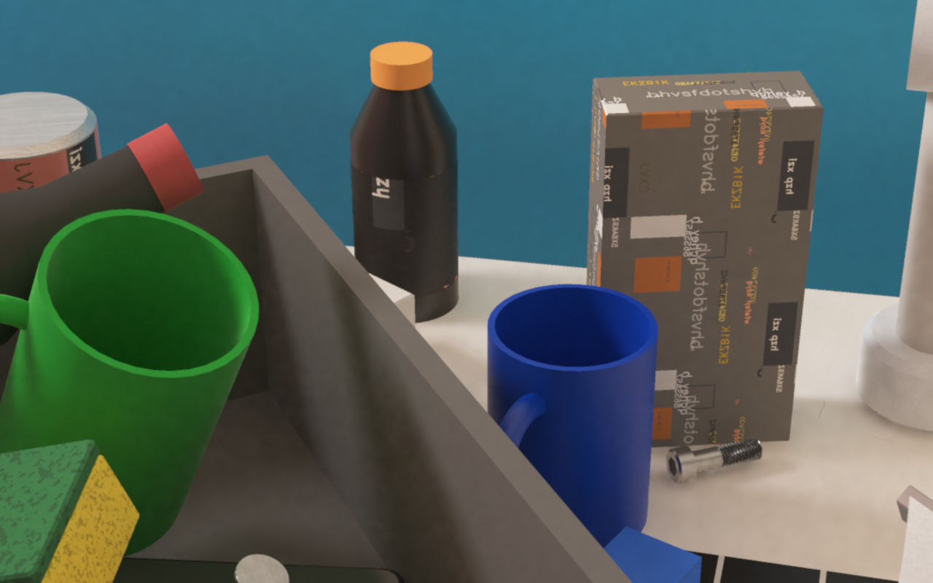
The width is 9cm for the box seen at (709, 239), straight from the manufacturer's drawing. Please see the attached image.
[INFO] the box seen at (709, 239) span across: 9cm
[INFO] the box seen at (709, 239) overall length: 16cm
